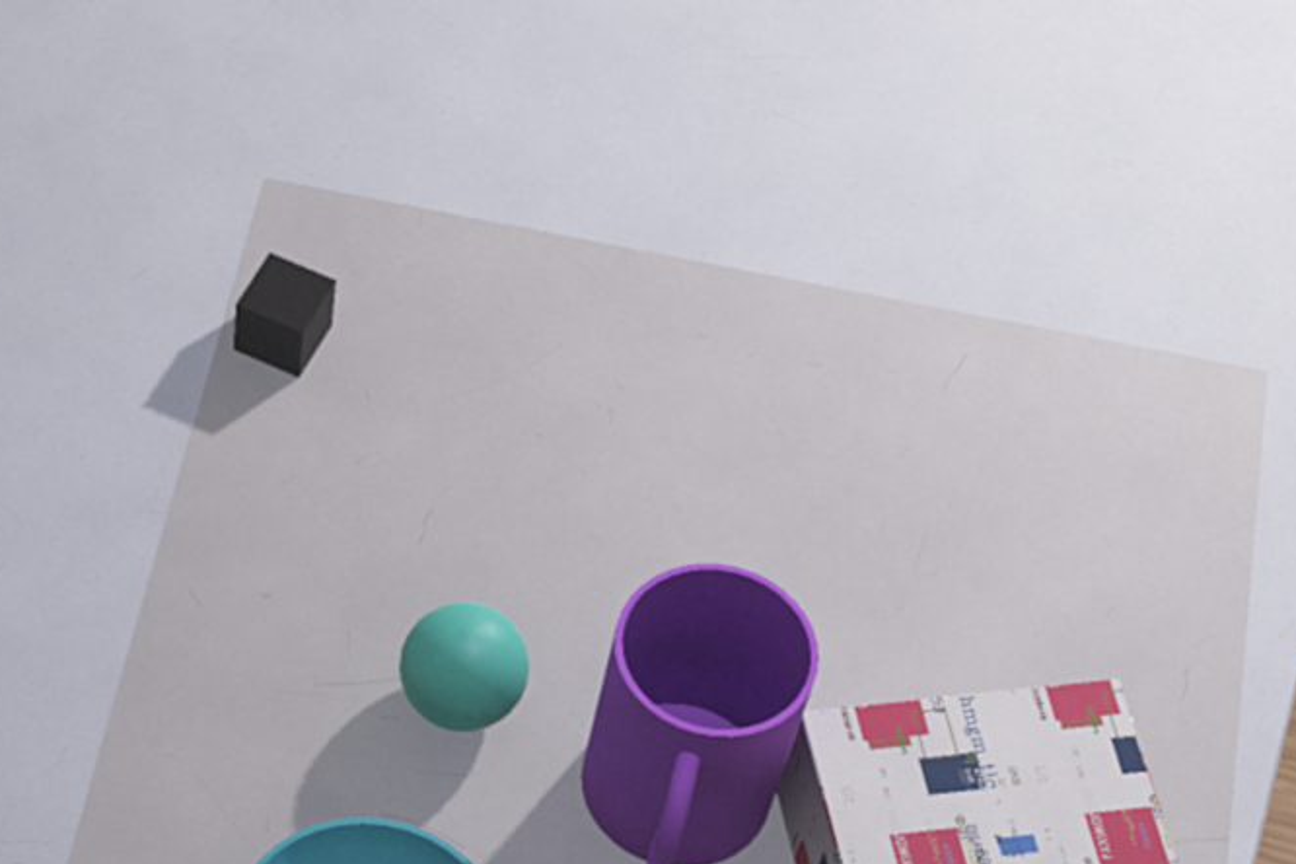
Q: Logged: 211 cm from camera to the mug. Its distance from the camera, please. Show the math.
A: Distance ~ 211.0 cm, as given
Answer: 211.0 cm
